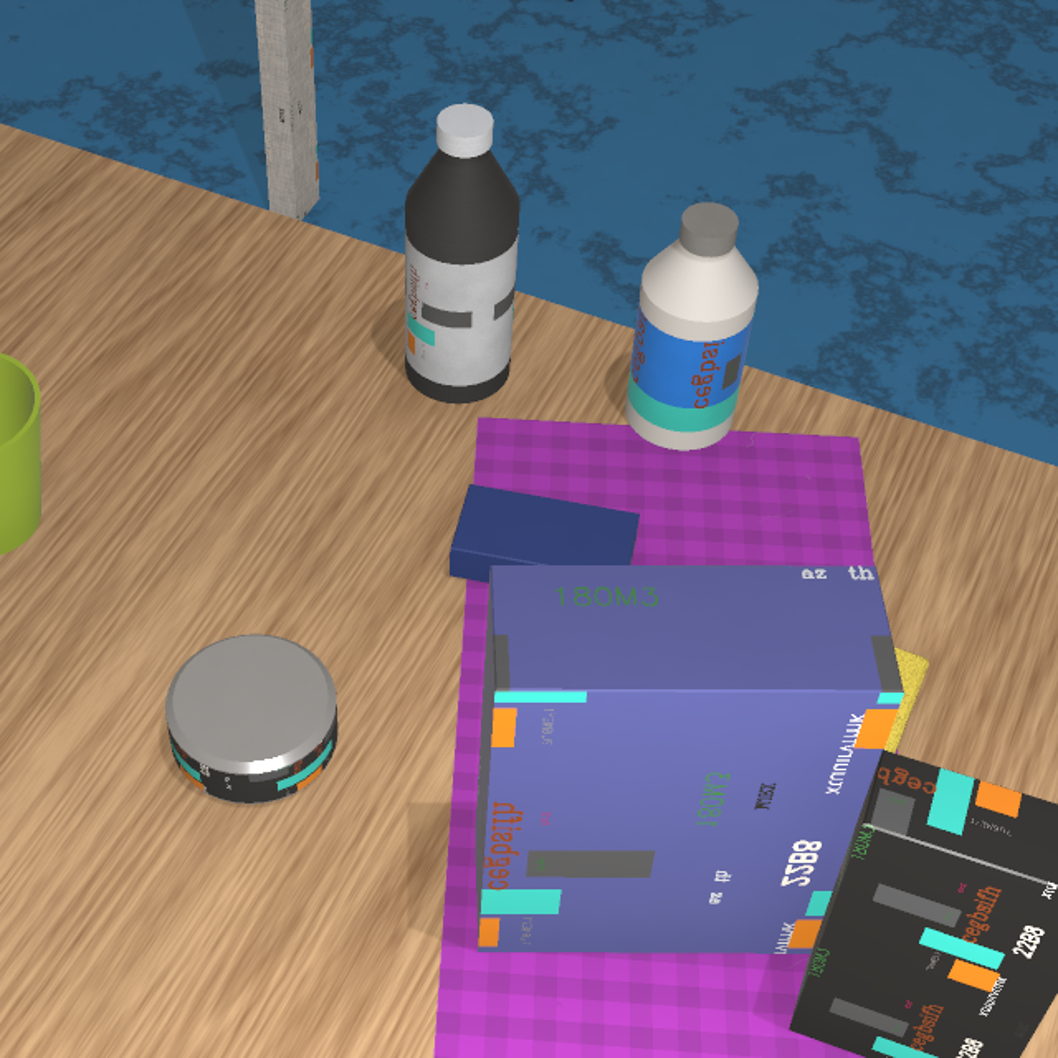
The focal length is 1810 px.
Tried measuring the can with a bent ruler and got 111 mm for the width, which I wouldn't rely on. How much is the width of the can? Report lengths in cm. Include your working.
Distance ≈ 88.5 cm
Edges: (168, 723), (336, 715)
Size in the image = √((336 - 168)² + (723 - 715)²) = 168 px
Actual size = distance · size in the image / focal length = 88.5 · 168 / 1810 = 8.2 cm
